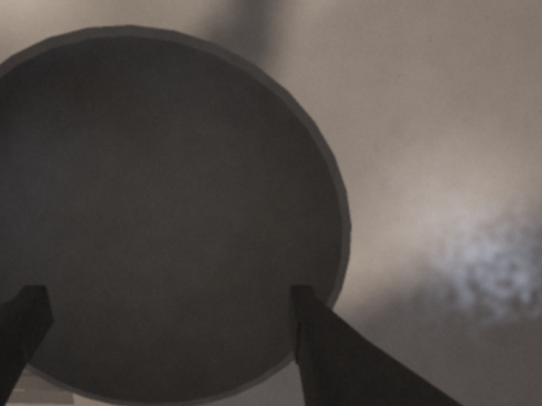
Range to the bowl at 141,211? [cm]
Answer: 16.5 centimeters
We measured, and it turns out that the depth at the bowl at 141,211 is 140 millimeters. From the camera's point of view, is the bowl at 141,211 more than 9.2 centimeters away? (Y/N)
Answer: Y
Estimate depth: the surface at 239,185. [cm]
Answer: 13.9 centimeters
